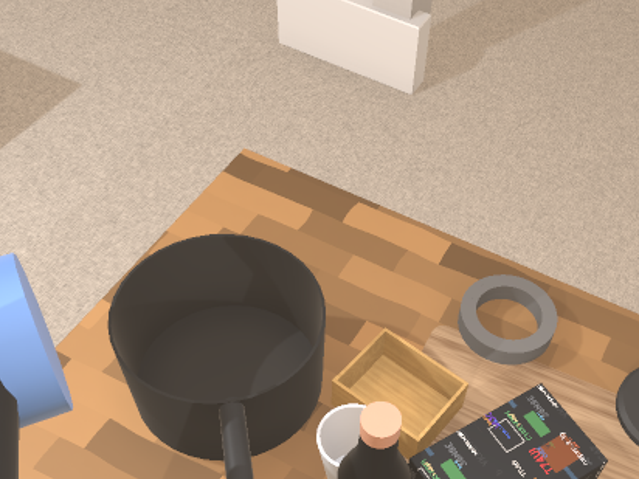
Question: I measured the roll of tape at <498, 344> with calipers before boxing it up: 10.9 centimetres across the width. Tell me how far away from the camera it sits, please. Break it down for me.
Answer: Real size ≈ 10.9 cm (as stated)
Opposite edges: (460, 304), (553, 335)
Apparent size = √((553 − 460)² + (335 − 304)²) = 98 px
Focal length ≈ 820 px
Distance from the camera = focal length × real size ÷ apparent size = 820 × 10.9 ÷ 98 = 91.2 cm
